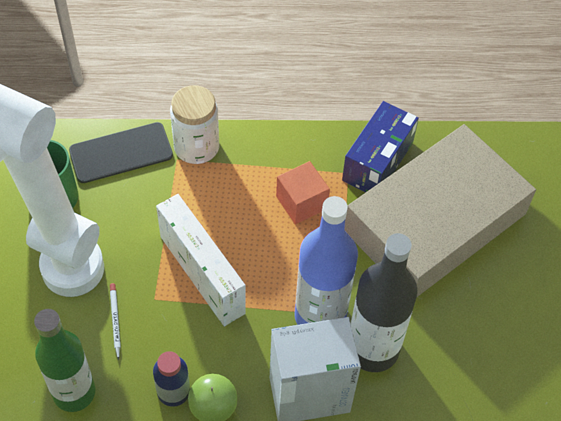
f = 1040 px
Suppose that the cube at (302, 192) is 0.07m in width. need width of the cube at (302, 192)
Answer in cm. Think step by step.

Actual size = 7.0 cm (given)
Answer: 7.0 cm
